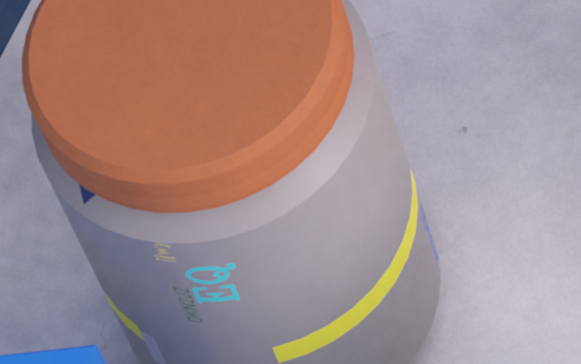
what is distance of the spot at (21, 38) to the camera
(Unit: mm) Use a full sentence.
The spot at (21, 38) is at a depth of 818 millimeters.
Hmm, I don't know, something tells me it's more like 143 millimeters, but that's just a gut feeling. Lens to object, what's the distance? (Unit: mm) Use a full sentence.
Measured from the camera, the spot at (21, 38) is 818 millimeters away.
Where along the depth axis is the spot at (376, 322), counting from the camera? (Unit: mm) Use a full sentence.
The spot at (376, 322) has a depth from the camera of 718 millimeters.
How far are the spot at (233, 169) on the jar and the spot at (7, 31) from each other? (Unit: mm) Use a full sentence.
The segment joining the spot at (233, 169) on the jar and the spot at (7, 31) has a length of 174 millimeters.
